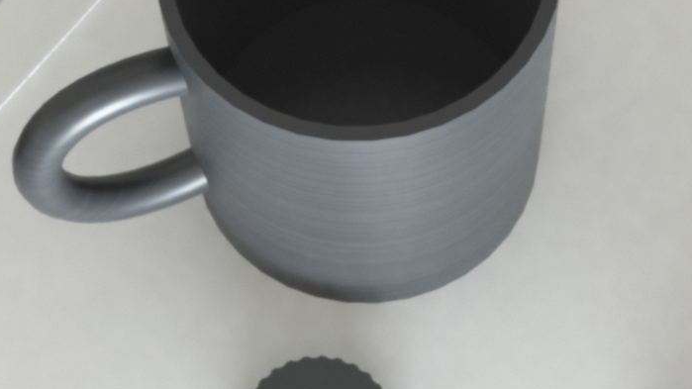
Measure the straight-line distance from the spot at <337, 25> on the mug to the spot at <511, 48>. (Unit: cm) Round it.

4 centimetres.

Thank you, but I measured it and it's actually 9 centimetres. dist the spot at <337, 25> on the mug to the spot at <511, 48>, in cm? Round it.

9 centimetres.

